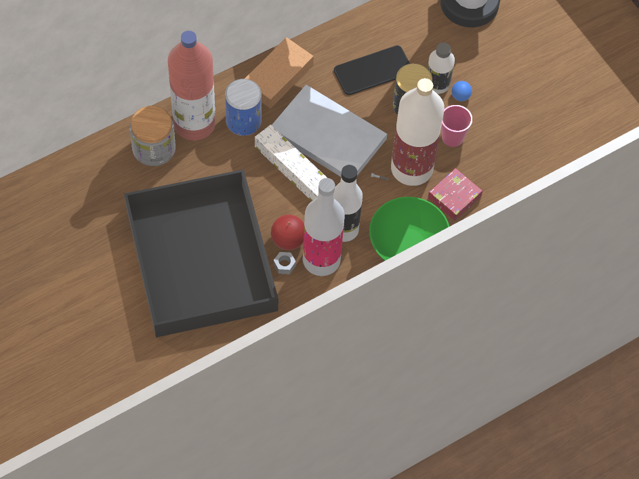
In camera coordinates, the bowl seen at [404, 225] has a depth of 11 feet.
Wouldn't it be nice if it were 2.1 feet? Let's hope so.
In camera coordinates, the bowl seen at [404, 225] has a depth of 11 feet.
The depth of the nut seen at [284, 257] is 10.8 feet.
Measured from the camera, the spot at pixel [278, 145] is 11.1 feet away.
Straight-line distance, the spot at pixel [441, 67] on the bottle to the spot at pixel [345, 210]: 1.4 feet.
